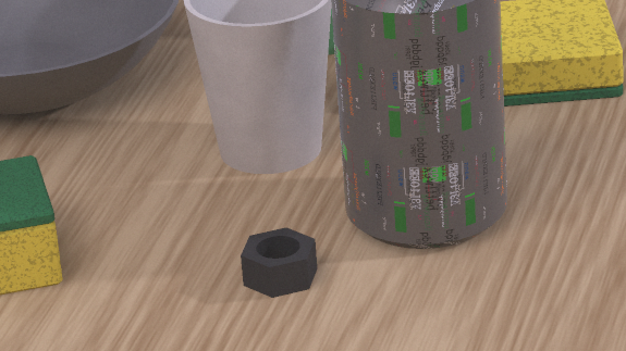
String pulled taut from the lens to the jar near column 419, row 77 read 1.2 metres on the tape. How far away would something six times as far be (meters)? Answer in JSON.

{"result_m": 7.2}

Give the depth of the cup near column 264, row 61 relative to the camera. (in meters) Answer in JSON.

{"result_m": 1.28}

